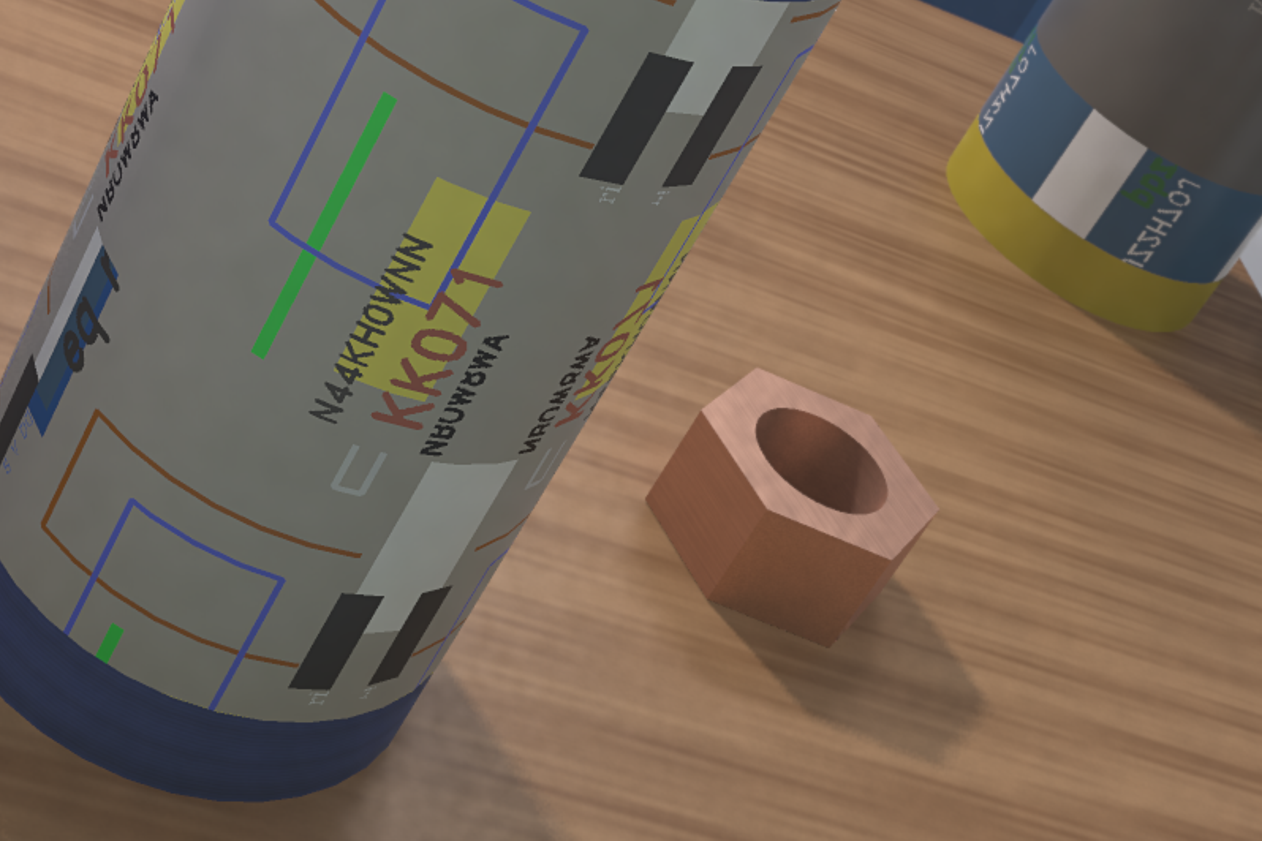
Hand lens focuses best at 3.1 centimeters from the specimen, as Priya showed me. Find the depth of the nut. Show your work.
Actual span: about 3.9 cm
Endpoints: (687, 435), (889, 579)
Span in pixels = sqrt((889 - 687)^2 + (579 - 435)^2) = 248 px
Focal length: about 2320 px
Depth = focal length * actual span / span in pixels = 2320 * 3.9 / 248 = 36.5 cm
